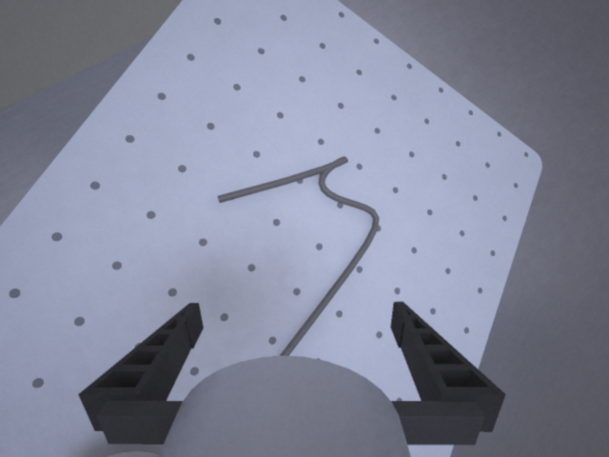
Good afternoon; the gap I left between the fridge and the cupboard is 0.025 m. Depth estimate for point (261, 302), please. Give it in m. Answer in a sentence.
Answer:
The z-distance from the camera to point (261, 302) is 0.249 m.
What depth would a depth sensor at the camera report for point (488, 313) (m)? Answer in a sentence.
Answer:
The depth of point (488, 313) is 0.313 m.
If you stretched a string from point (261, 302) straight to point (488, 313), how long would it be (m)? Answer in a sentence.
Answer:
The straight-line distance between point (261, 302) and point (488, 313) is 0.257 m.
